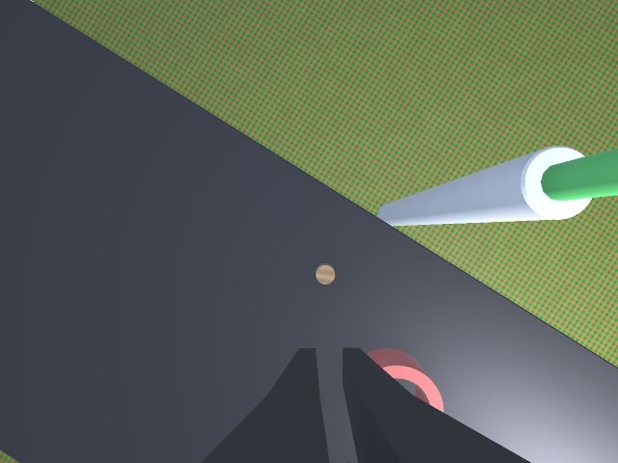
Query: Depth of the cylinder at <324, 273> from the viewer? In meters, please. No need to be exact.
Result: In camera coordinates, the cylinder at <324, 273> has a depth of 0.35 m.
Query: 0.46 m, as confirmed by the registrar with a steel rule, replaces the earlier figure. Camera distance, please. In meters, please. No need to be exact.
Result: The camera sees the cylinder at <324, 273> at a depth of 0.46 m.
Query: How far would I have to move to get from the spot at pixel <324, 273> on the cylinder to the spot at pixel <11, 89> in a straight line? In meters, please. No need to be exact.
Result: Between the spot at pixel <324, 273> on the cylinder and the spot at pixel <11, 89>, the distance is 0.62 m.
